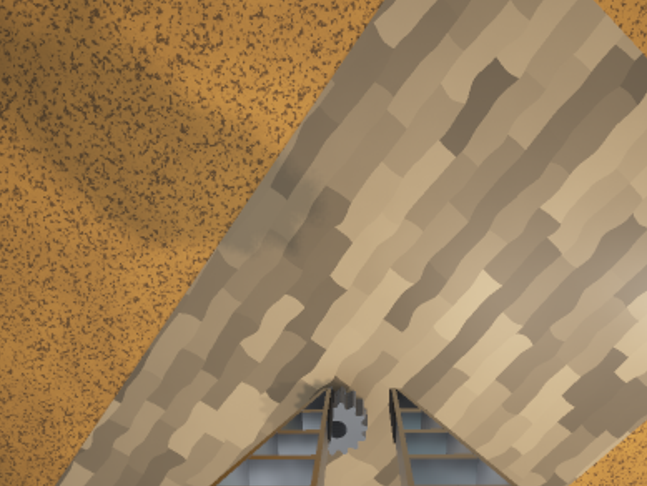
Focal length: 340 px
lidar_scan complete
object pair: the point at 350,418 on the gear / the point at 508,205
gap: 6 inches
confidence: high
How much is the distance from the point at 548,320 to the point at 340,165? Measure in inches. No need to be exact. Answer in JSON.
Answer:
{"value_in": 6}
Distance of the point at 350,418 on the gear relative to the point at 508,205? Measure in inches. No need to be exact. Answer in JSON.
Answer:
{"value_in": 6}
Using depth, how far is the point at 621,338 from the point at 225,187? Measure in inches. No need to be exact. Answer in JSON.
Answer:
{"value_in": 10}
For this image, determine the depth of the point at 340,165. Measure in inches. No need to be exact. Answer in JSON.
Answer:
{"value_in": 7}
